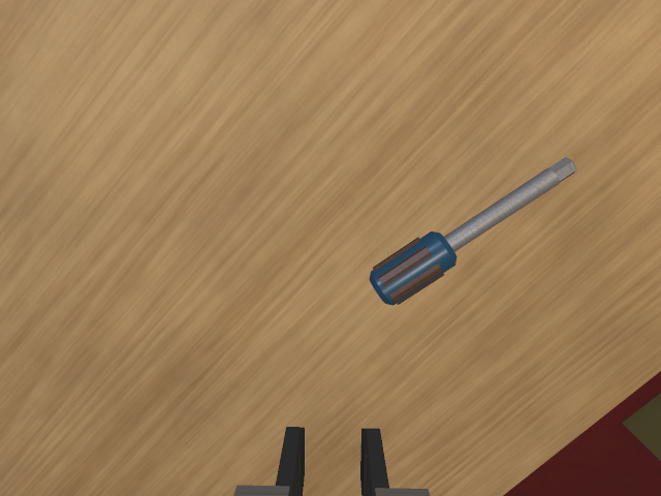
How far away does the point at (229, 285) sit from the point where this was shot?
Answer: ~8.8 inches
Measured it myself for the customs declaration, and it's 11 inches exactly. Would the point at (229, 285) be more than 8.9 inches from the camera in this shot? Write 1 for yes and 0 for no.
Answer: 1
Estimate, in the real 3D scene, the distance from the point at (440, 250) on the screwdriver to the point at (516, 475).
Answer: ~8.3 inches
